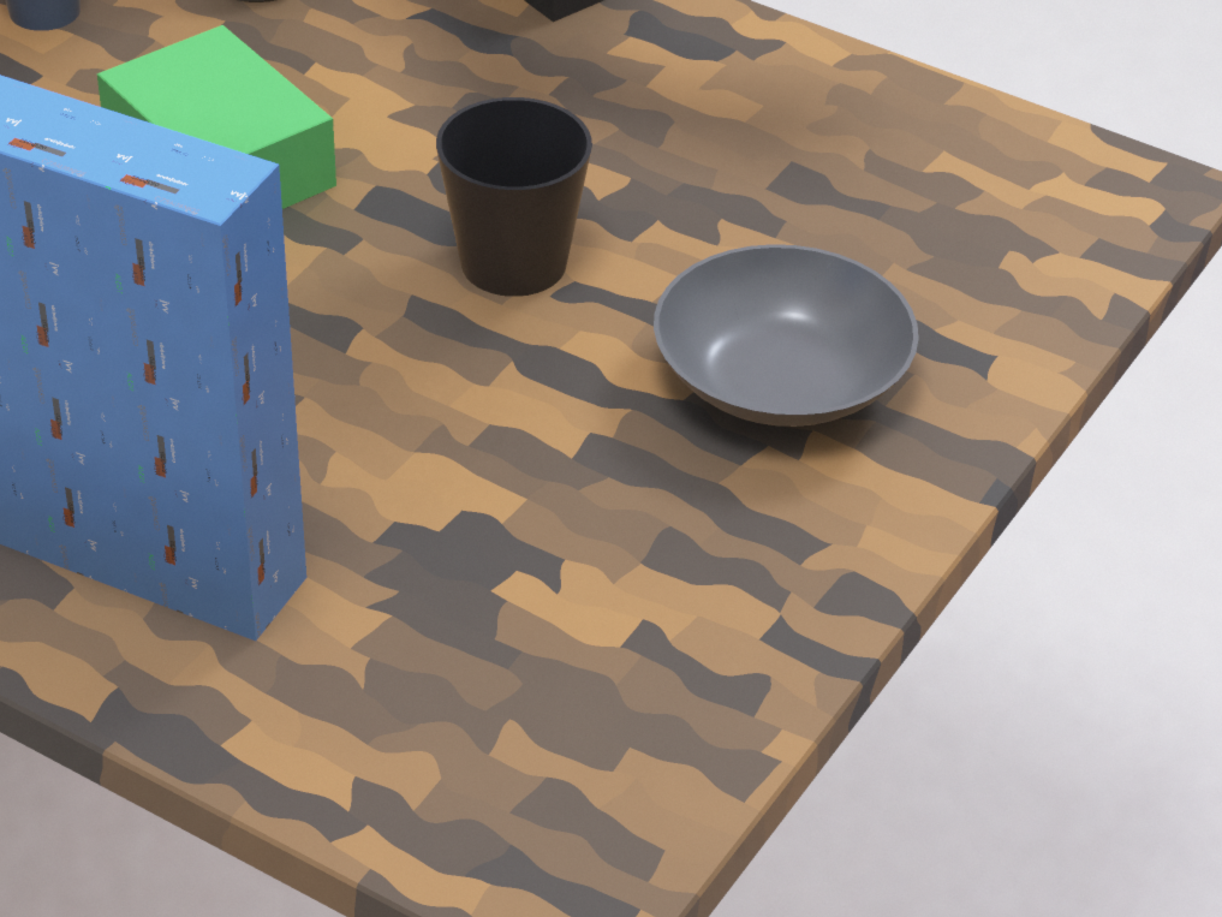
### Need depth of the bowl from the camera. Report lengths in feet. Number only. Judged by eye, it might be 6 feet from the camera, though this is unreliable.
5

